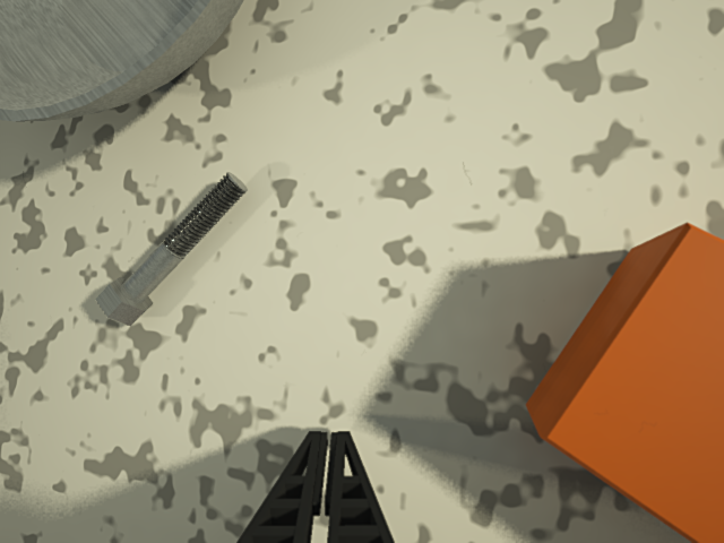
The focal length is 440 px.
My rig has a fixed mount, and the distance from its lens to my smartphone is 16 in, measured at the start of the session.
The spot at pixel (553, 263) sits 4.3 in from the camera.
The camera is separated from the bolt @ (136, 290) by 5.1 in.
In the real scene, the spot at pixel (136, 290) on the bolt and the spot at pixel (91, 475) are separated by 2.5 in, point to point.
